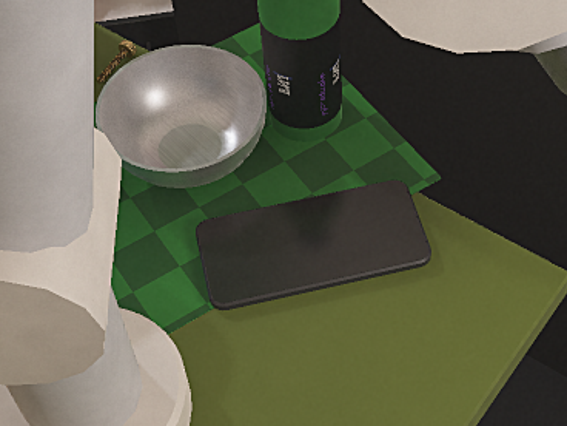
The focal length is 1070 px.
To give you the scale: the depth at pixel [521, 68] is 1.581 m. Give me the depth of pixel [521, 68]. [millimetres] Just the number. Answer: 1581
